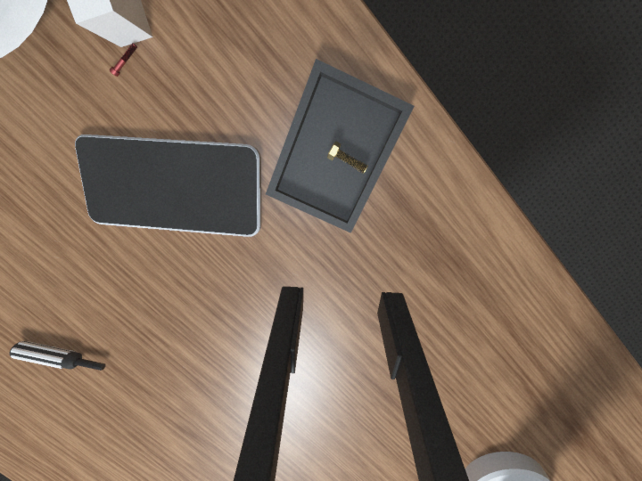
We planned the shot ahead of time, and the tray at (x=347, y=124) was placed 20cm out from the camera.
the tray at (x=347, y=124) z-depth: 20cm
